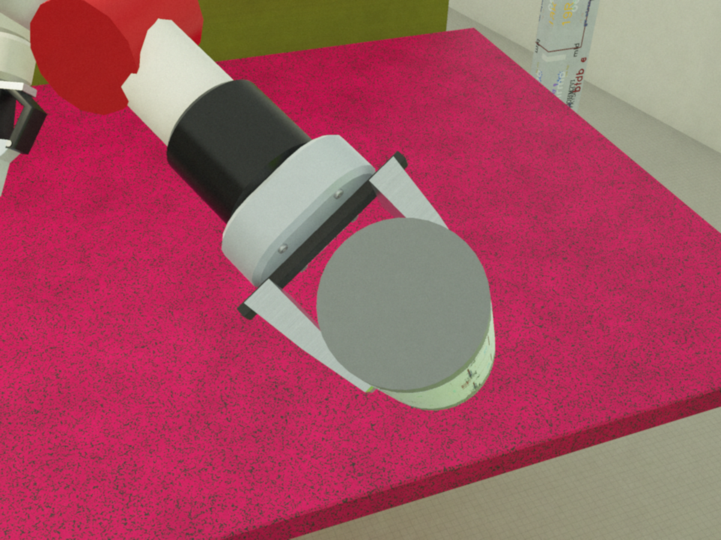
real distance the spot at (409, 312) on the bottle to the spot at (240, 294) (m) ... 0.614
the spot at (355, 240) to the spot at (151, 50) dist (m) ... 0.171
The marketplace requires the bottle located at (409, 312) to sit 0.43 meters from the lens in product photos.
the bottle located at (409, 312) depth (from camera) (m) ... 0.302
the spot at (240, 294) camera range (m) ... 0.901
